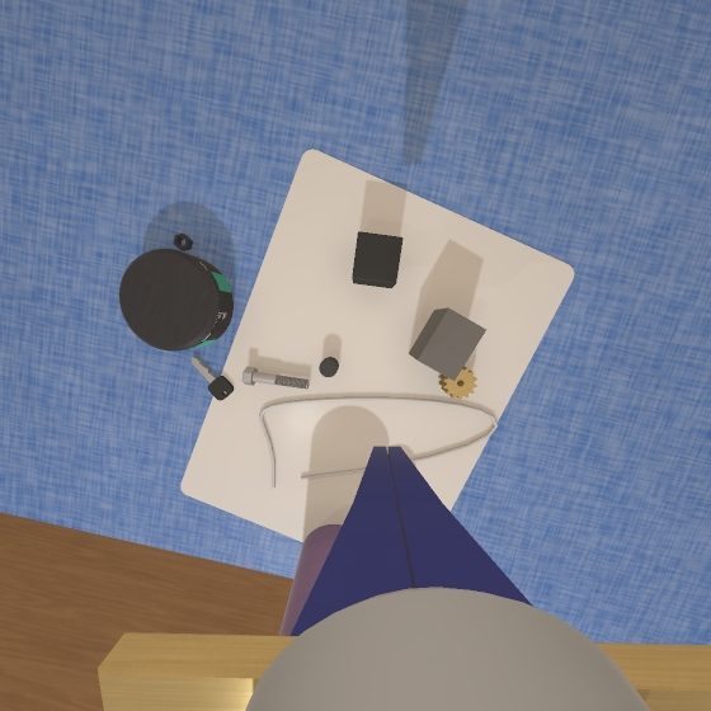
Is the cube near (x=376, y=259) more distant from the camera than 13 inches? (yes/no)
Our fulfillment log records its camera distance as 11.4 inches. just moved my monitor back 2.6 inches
No
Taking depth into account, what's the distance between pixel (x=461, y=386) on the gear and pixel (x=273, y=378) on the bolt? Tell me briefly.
Straight line: 9.1 inches.
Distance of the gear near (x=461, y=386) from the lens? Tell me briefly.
13 inches.
